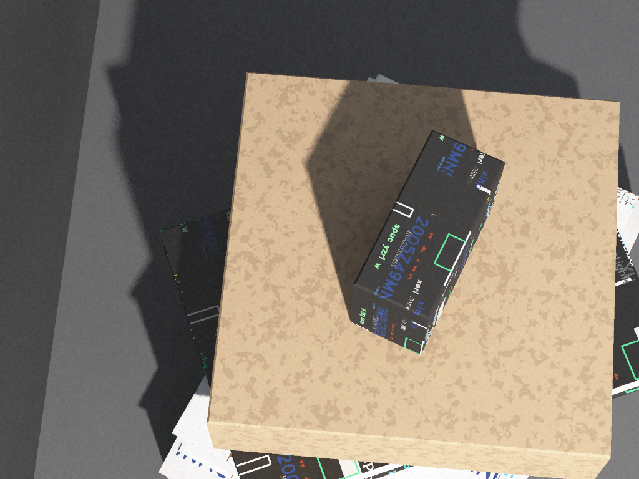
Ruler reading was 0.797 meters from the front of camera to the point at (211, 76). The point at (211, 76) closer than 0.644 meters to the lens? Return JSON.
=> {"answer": false}
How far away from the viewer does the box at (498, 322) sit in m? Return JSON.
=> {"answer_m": 0.616}
